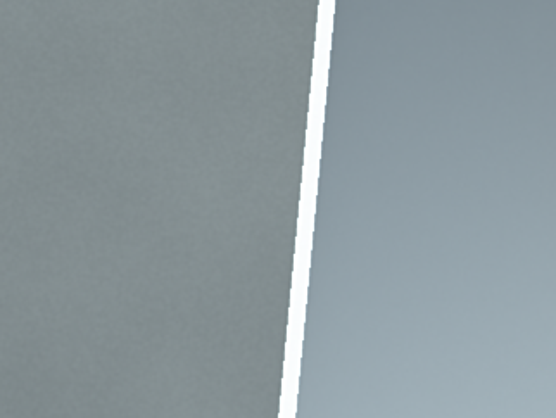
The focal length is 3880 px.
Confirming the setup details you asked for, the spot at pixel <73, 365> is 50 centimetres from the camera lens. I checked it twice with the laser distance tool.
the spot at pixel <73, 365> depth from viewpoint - 50 centimetres
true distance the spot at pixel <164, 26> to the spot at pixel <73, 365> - 5 centimetres
